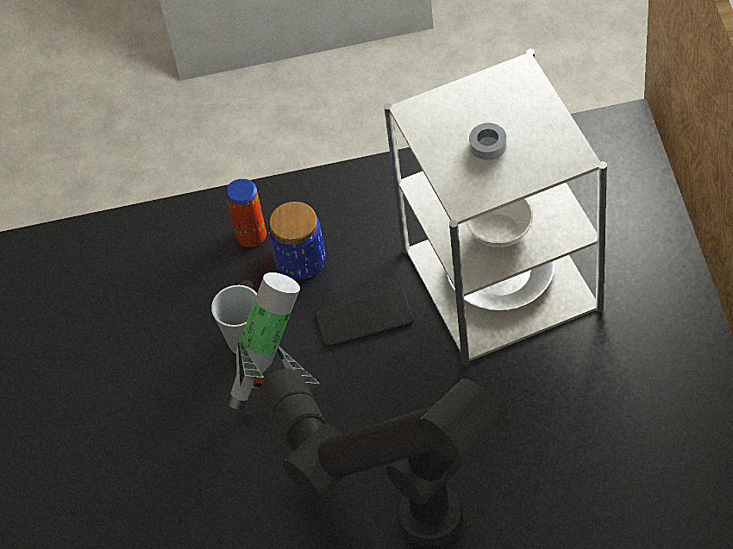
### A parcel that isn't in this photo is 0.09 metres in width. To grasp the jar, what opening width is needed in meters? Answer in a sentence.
I'd say 0.08 metres.

